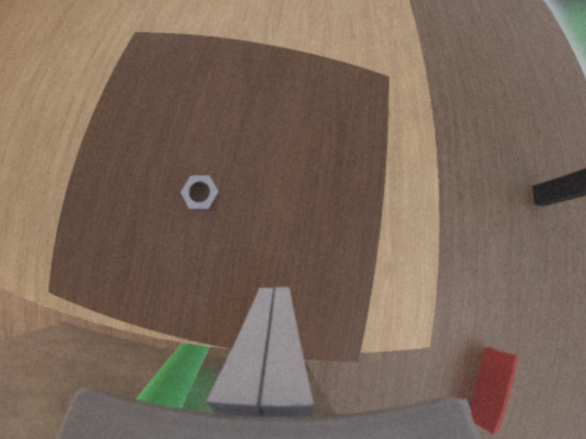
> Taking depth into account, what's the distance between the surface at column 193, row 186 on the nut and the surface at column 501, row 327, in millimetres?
1826 mm
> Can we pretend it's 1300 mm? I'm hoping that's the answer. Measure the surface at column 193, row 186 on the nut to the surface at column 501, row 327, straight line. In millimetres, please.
1826 mm
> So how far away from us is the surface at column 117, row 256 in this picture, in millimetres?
296 mm
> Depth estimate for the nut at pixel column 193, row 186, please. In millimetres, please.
310 mm
